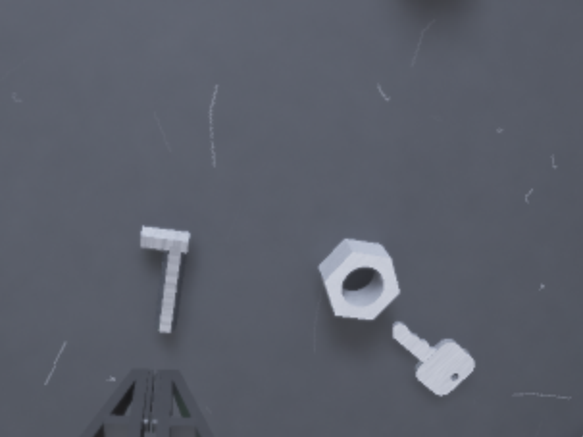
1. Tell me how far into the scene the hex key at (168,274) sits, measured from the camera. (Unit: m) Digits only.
0.211
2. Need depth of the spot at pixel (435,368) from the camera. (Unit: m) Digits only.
0.246
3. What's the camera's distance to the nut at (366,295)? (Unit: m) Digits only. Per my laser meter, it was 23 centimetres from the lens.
0.23
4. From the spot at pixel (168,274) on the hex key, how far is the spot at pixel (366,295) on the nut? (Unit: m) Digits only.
0.077
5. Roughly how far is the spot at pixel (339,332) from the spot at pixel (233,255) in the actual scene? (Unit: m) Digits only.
0.056
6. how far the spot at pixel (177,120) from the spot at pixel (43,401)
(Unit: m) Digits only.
0.137
